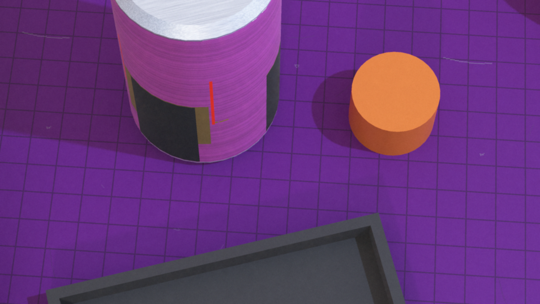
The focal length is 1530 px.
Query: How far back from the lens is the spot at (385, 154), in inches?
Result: 26.3 inches.
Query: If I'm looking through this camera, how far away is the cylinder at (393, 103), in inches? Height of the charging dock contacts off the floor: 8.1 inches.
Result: 25.6 inches.
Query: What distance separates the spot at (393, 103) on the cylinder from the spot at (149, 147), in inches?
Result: 4.3 inches.
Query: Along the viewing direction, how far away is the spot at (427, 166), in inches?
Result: 26.2 inches.
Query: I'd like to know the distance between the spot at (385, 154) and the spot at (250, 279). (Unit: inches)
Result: 3.3 inches.
